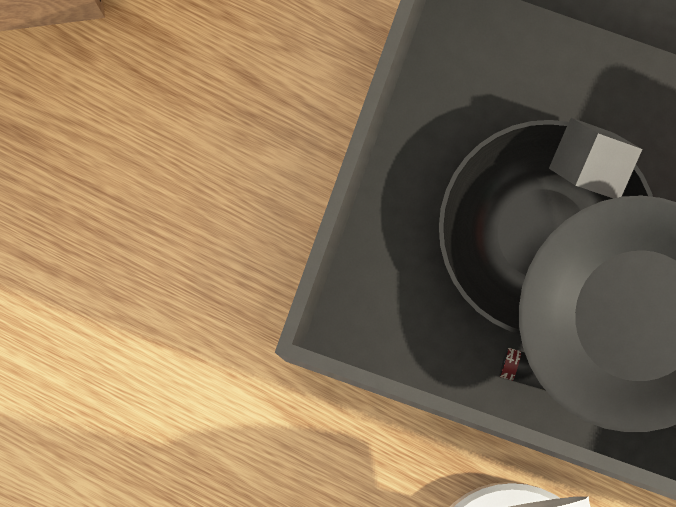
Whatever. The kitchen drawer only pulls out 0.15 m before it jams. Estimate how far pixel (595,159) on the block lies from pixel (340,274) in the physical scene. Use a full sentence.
Going straight from pixel (595,159) on the block to pixel (340,274) covers 0.2 m.

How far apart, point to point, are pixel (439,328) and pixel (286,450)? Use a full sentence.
In the real scene, pixel (439,328) and pixel (286,450) are separated by 0.13 m, point to point.

